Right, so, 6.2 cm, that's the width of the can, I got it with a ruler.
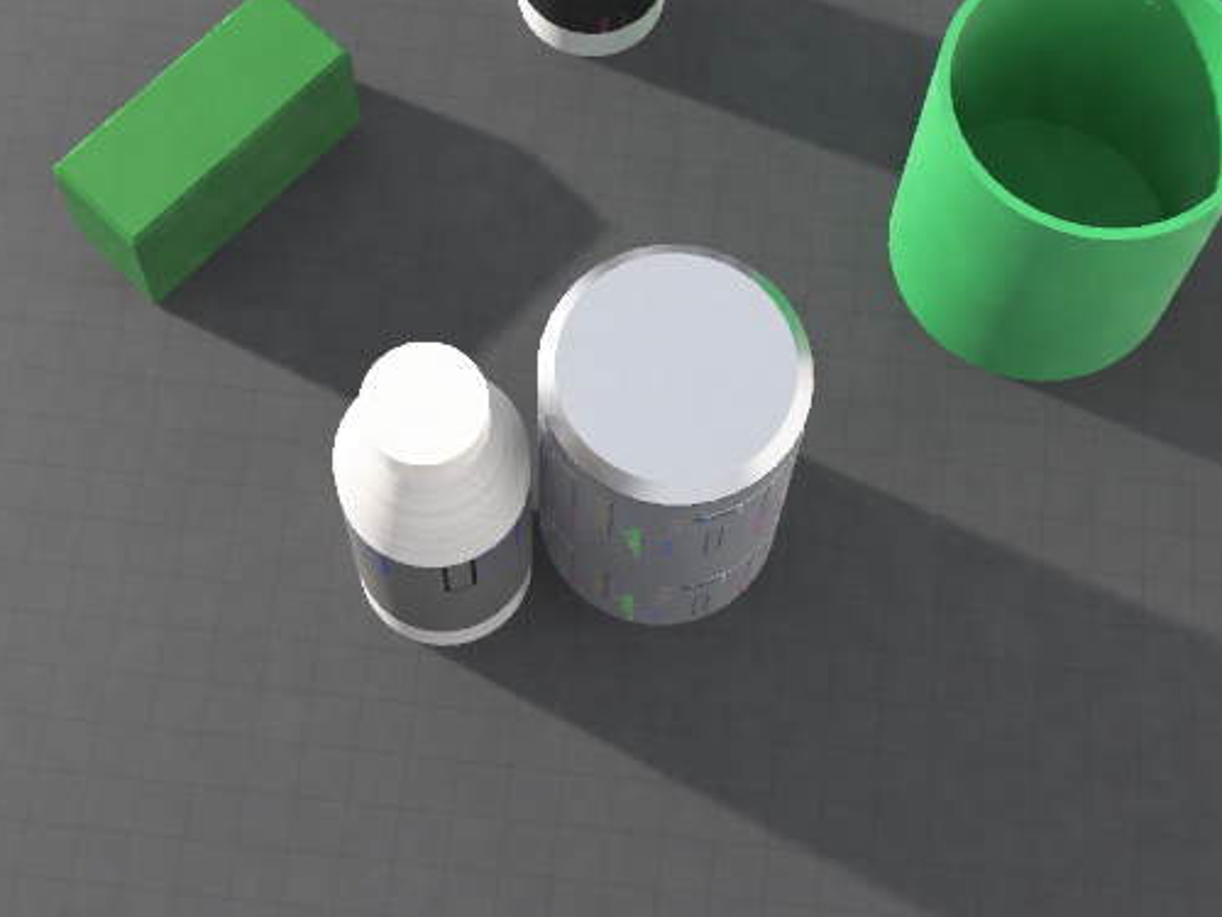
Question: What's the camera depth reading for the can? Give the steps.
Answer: Real size = 6.2 cm (from the question)
Endpoints: (538, 435), (800, 435)
Apparent size = 800 − 538 = 262 px
Focal length ≈ 2570 px
Distance = focal length × real size ÷ apparent size = 2570 × 6.2 ÷ 262 = 60.8 cm
